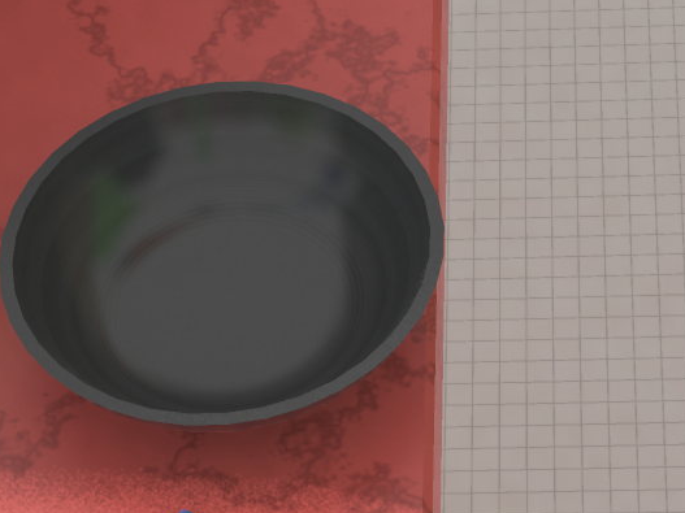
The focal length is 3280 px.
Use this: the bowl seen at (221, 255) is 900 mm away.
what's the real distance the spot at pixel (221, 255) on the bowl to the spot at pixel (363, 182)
44 mm
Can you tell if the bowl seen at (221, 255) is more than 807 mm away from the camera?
yep
